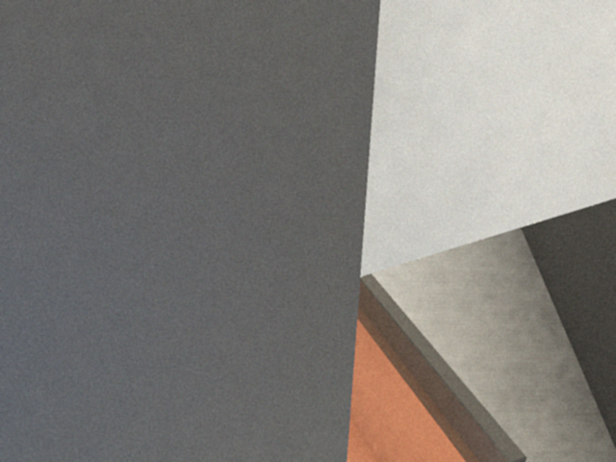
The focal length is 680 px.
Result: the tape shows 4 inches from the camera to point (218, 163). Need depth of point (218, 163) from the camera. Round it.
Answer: 4 inches
